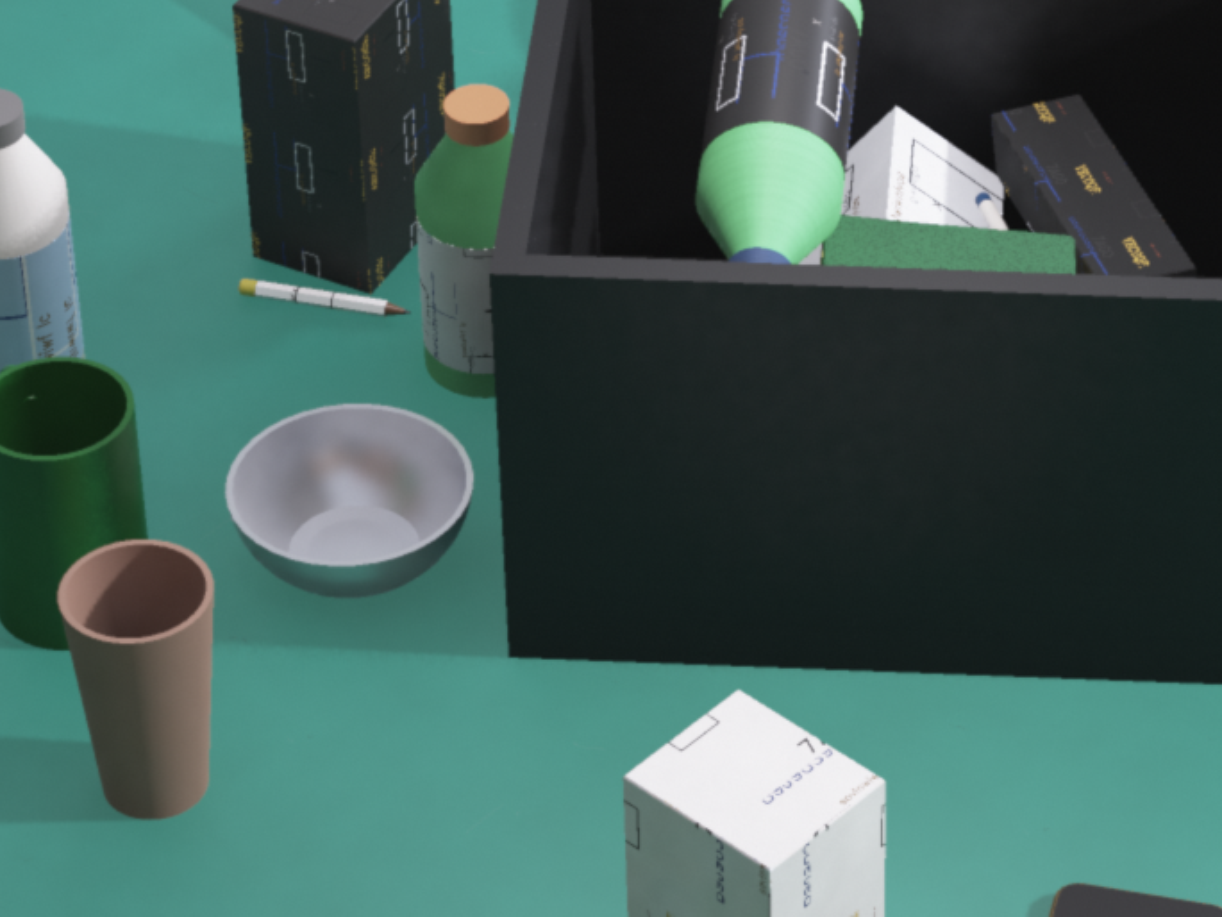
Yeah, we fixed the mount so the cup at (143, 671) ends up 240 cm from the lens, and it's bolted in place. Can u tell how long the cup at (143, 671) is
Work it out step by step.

Depth ≈ 240.0 cm (your figure)
Edges: (124, 543), (187, 811)
Apparent span = √((187 − 124)² + (811 − 543)²) = 275 px
Focal length ≈ 5590 px
True span = depth × apparent span ÷ focal length = 240.0 × 275 ÷ 5590 = 11.8 cm
